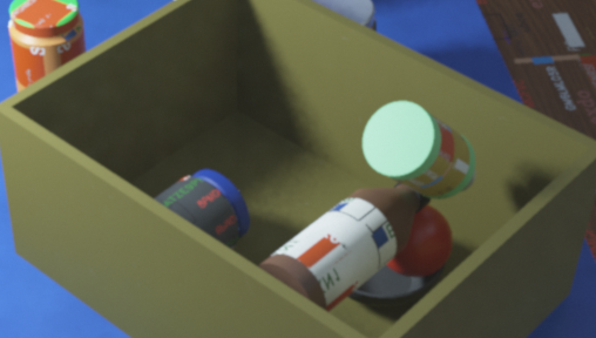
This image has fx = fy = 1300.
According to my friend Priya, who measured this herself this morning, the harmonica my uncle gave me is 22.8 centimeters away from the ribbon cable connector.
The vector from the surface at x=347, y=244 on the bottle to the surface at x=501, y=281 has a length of 12 centimeters.
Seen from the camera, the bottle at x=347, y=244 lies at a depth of 100.4 centimeters.
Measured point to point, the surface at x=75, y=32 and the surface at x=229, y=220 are 24.9 centimeters apart.
